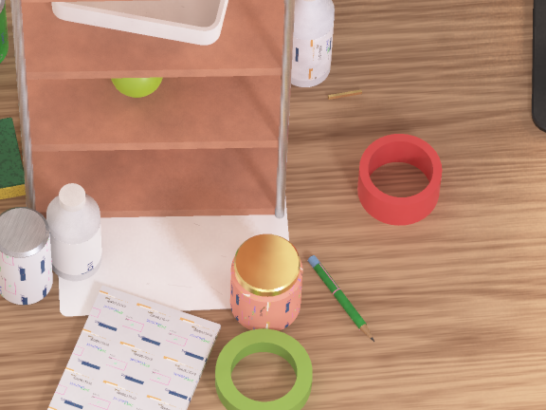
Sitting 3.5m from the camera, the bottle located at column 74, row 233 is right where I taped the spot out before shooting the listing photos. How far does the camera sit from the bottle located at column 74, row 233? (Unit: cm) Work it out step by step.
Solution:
Distance from the camera ≈ 350.0 cm (your figure)
There's nothing to calculate: the depth is 350.0 cm.
